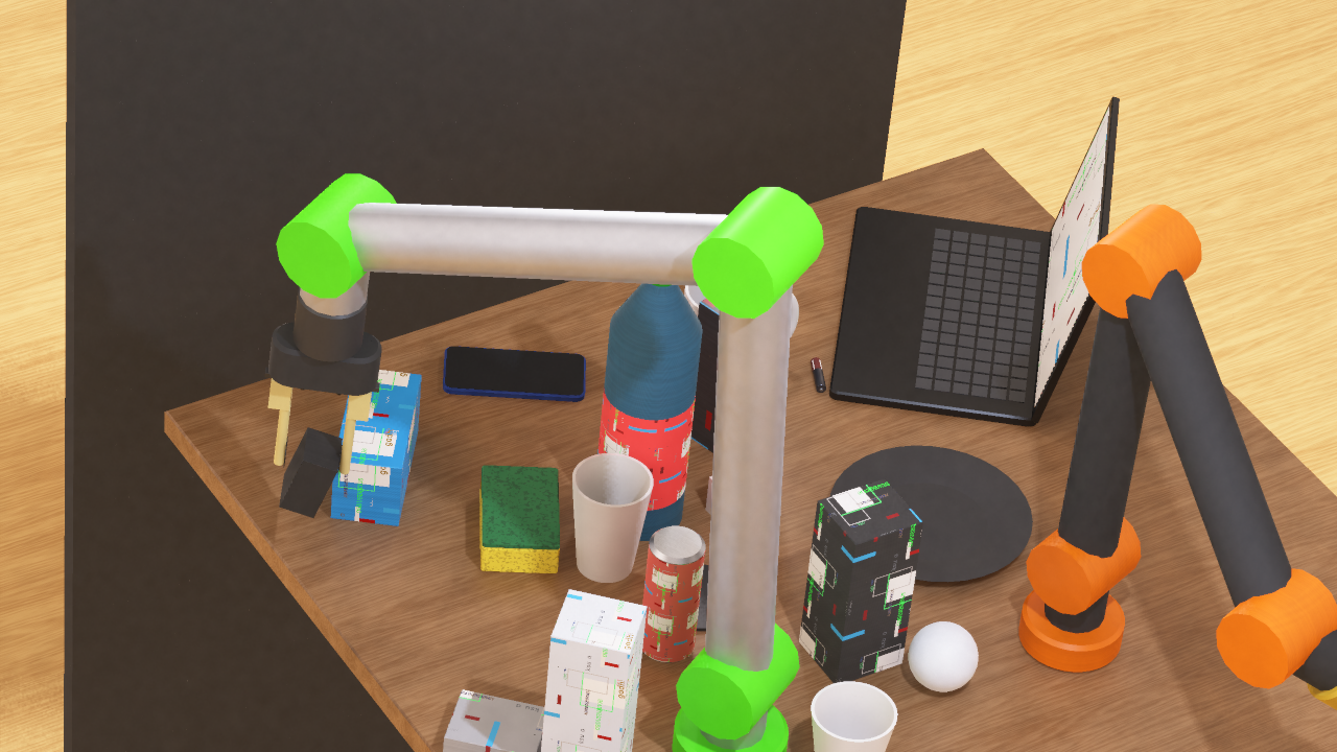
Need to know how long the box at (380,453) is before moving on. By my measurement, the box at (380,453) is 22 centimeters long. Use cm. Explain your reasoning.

Real span = 22.0 cm, as given
So the length is 22.0 cm.
